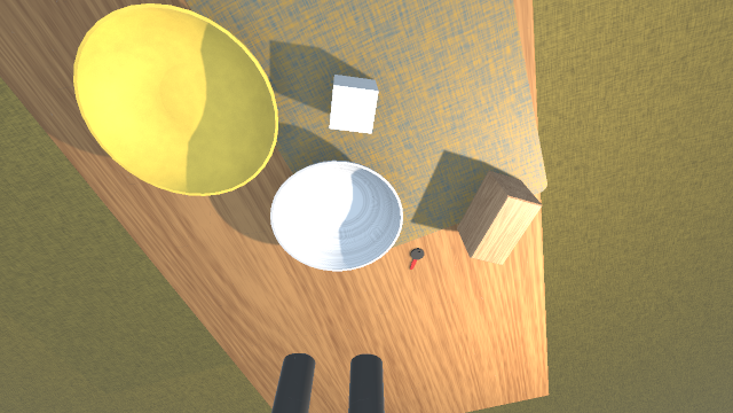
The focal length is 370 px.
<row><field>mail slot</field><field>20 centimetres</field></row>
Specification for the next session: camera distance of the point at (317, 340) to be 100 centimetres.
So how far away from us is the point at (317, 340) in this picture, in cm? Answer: 63.1 centimetres.
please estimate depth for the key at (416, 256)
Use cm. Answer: 53.8 centimetres.
